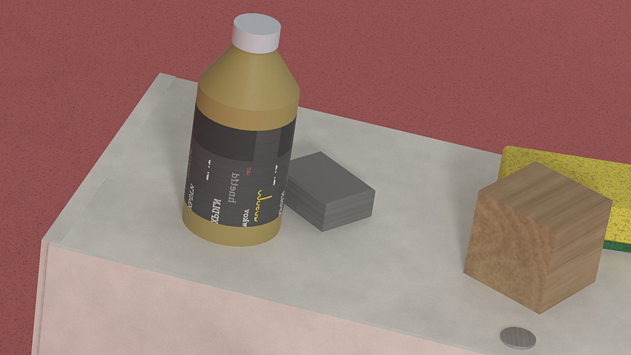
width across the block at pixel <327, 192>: 0.06 meters.
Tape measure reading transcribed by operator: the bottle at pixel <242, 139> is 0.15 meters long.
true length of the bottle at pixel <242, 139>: 0.15 meters.
